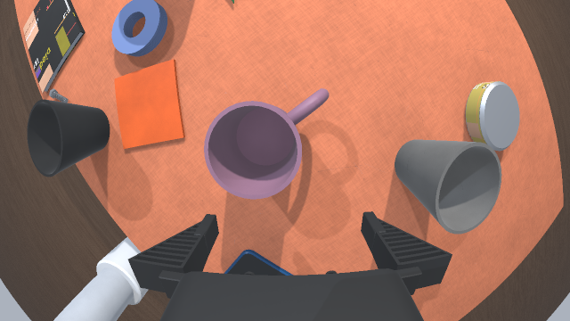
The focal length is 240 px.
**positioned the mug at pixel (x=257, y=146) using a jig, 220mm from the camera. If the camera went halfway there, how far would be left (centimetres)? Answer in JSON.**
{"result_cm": 11}

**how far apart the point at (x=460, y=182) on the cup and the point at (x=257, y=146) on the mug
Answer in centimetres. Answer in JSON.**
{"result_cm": 19.2}

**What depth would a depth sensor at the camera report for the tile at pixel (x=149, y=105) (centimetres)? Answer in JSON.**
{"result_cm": 21.2}

